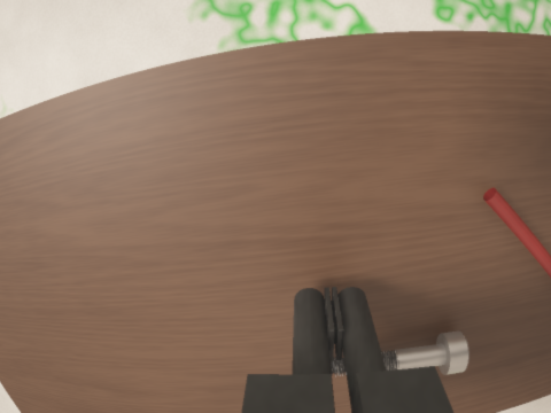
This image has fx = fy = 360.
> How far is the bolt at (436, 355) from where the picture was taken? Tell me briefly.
The bolt at (436, 355) has a depth from the camera of 13.2 centimeters.
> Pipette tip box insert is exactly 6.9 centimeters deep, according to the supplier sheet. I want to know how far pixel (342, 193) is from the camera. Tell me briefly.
Relative to the camera, pixel (342, 193) sits at a depth of 12.8 centimeters.
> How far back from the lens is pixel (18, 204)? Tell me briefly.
Pixel (18, 204) is at a depth of 14.1 centimeters.
